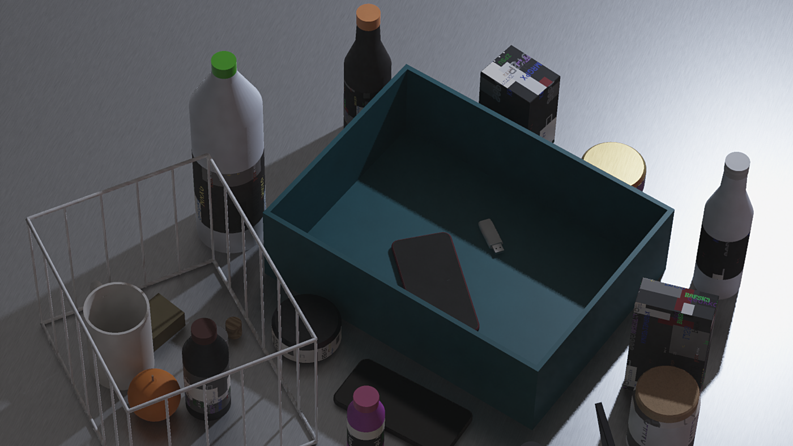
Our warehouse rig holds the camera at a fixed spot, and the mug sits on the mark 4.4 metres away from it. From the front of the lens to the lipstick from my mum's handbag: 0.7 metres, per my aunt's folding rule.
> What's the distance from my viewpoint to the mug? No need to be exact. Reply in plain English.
I'll go with the given 4.4 metres.
